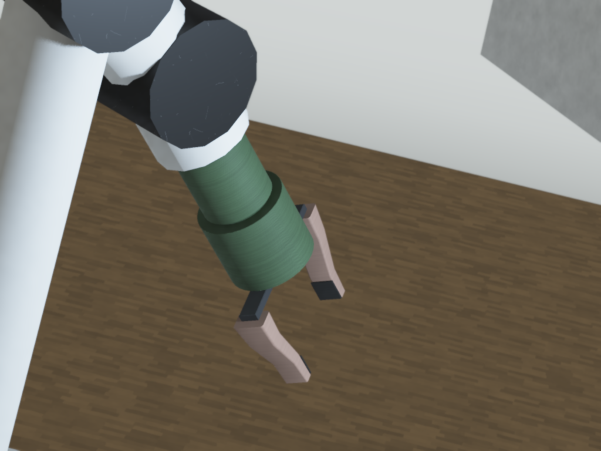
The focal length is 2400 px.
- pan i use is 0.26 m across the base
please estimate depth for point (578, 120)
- 6.9 m
